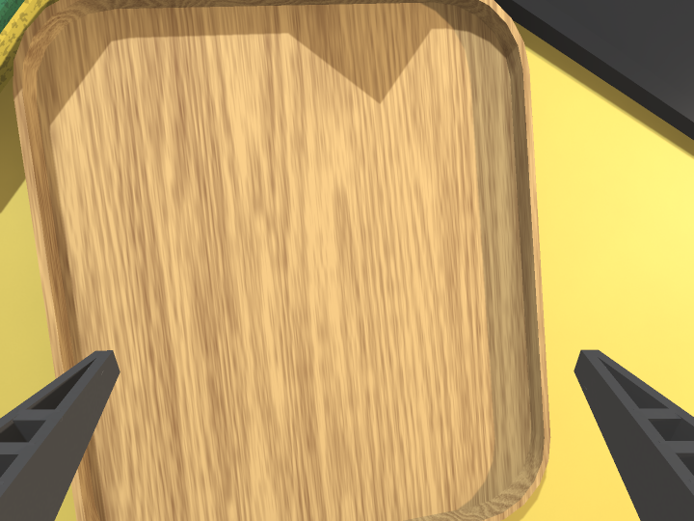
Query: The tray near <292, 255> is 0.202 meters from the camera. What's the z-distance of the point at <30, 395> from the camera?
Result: The depth is 0.191 meters.
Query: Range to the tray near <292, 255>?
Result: You said it's 0.202 meters.
